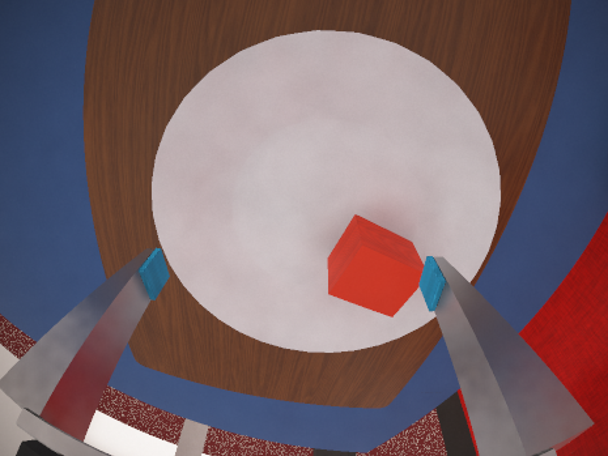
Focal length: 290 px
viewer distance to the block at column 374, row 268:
13 cm
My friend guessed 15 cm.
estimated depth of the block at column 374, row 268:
13 cm
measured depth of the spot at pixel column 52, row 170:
16 cm
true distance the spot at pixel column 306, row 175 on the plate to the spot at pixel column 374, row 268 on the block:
6 cm
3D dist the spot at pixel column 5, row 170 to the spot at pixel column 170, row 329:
23 cm
